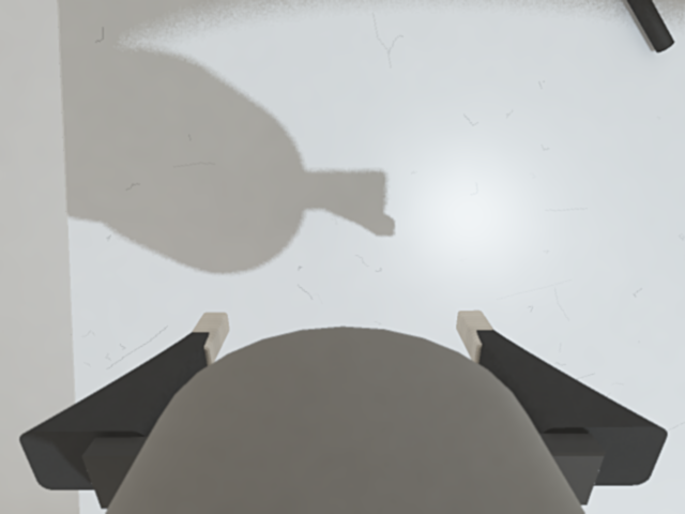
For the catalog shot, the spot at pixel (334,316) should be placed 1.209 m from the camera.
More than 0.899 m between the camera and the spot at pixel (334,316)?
no
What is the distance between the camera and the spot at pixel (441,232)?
approx. 0.2 m
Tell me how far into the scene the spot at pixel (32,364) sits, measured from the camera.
approx. 1.2 m
